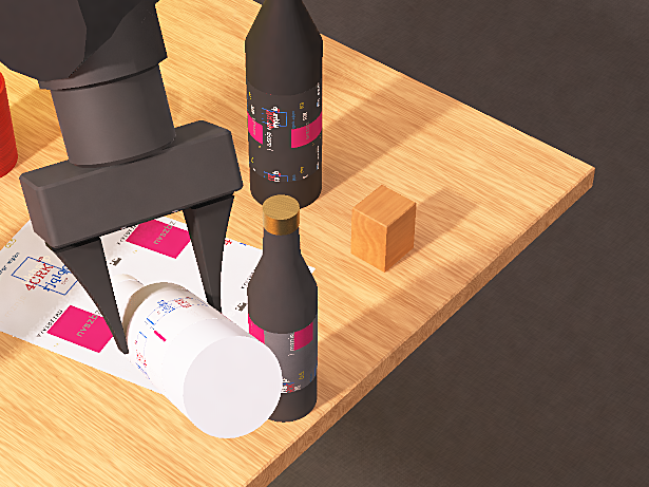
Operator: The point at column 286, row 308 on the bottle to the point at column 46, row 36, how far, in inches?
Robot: About 17.4 inches.
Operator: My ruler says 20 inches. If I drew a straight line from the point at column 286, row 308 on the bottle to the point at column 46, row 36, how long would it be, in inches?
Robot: 20 inches.
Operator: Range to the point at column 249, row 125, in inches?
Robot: About 66.3 inches.
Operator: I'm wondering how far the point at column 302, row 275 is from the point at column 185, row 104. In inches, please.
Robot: About 22.4 inches.
